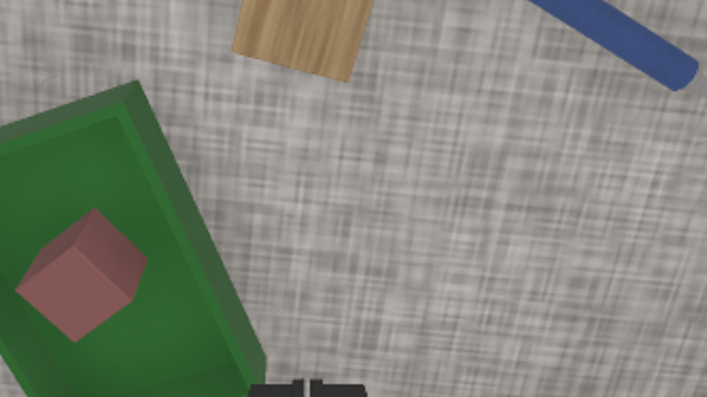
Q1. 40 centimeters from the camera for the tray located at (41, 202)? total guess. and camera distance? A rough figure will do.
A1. Approx. 39 centimeters.

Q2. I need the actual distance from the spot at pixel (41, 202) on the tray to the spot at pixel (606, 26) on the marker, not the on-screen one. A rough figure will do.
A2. Approx. 29 centimeters.

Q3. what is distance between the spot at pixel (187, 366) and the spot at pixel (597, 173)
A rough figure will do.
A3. Approx. 25 centimeters.

